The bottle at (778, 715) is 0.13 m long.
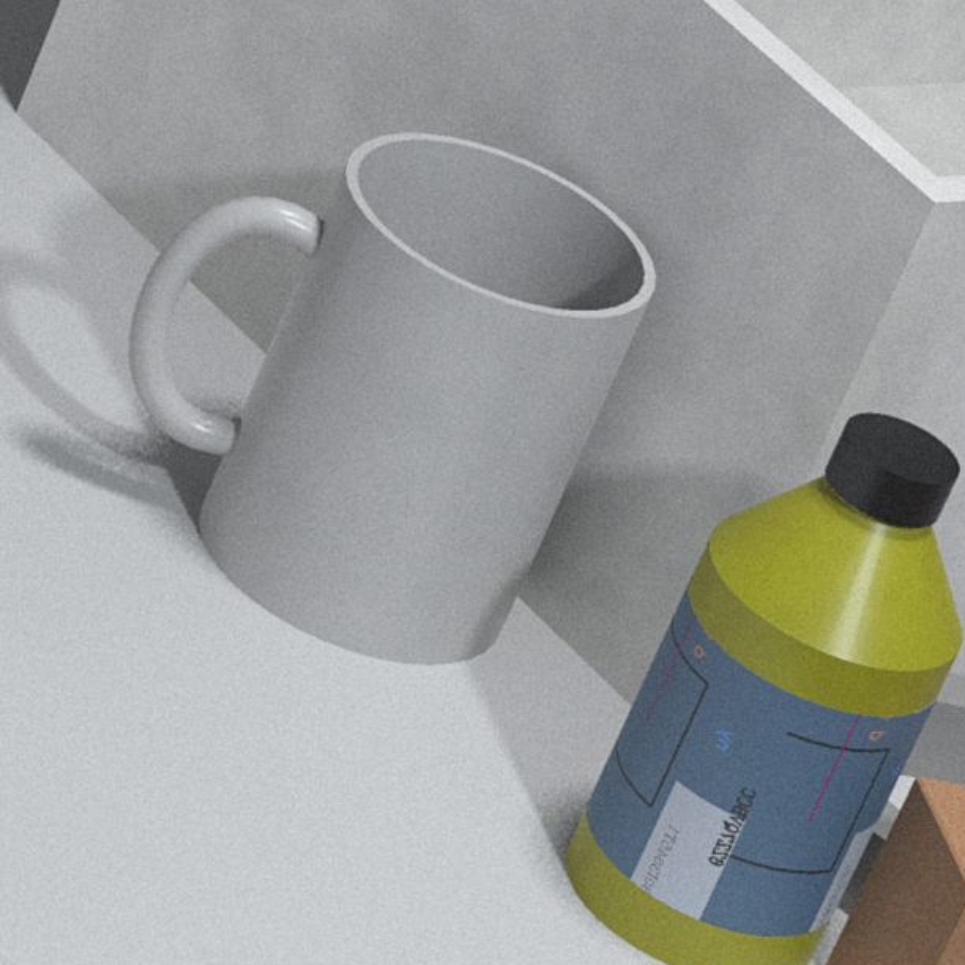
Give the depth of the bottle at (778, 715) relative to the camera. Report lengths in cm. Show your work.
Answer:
Physical size = 13.0 cm (given)
Endpoints: (662, 960), (913, 425)
Apparent size = √((913 - 662)² + (960 - 425)²) = 591 px
Focal length ≈ 7400 px
Depth = focal length × physical size / apparent size = 7400 × 13.0 / 591 = 162.8 cm
